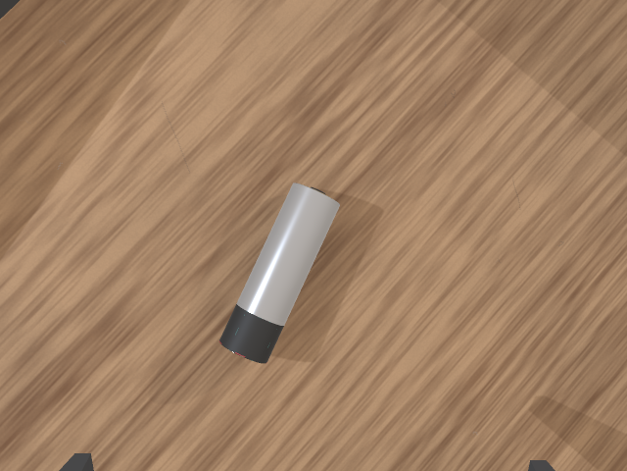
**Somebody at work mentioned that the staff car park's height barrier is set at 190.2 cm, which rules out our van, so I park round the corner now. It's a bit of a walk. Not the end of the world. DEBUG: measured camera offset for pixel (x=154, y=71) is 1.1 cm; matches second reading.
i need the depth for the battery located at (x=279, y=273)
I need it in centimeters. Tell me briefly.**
23.1 cm or so.

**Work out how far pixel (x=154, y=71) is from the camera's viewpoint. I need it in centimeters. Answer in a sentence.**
I think there's been a mix-up: it looks like 24 cm, not 1.1 cm.

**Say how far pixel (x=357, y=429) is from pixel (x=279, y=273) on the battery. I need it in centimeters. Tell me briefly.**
Roughly 8.2 cm in a straight line.

